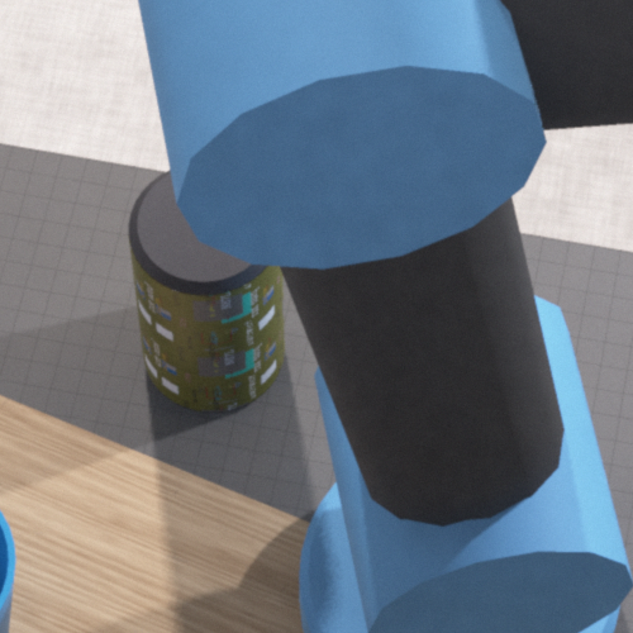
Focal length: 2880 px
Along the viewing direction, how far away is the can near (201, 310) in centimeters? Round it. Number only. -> 124
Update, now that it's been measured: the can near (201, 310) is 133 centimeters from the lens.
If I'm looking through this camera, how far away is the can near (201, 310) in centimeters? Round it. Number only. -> 133
